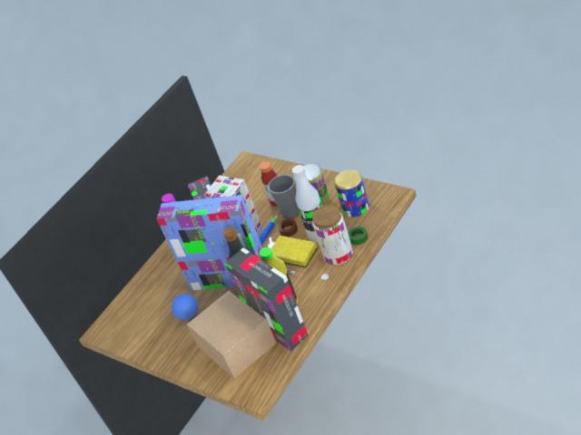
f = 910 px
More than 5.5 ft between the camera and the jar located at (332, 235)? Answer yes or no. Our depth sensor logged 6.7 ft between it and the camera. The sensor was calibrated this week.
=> yes
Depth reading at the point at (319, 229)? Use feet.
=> 6.7 ft
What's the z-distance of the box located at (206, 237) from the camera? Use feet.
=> 6.7 ft
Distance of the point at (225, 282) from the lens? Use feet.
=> 7 ft
